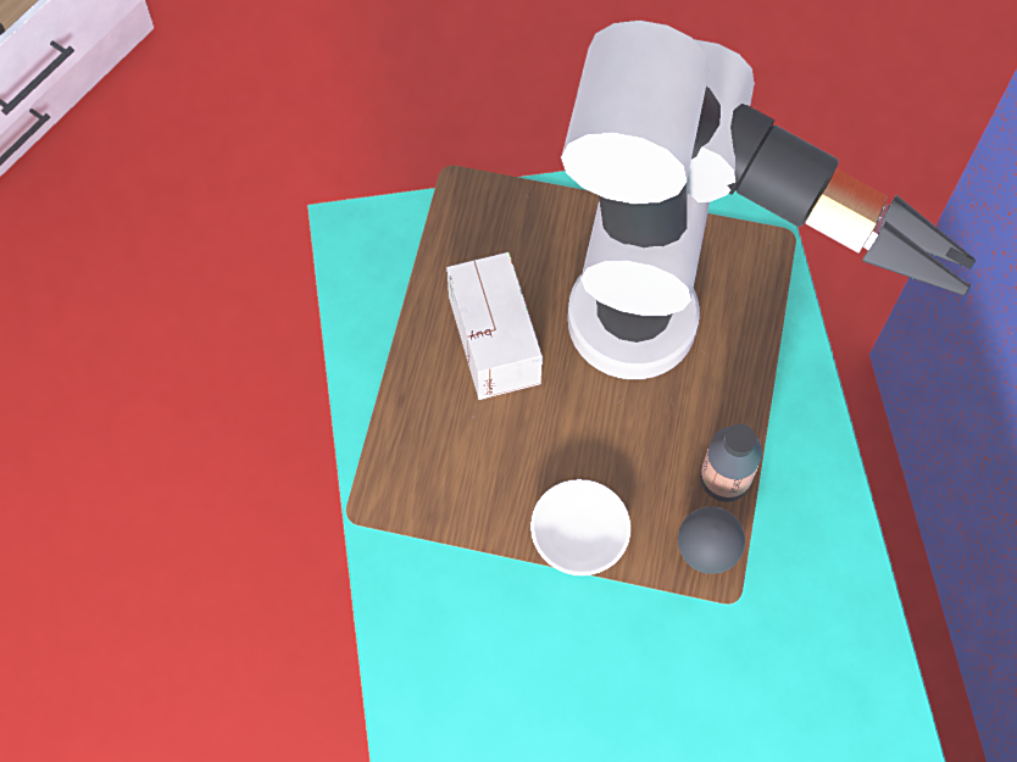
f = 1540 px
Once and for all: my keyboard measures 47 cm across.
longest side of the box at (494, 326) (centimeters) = 14
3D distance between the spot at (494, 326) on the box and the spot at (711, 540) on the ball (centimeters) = 31
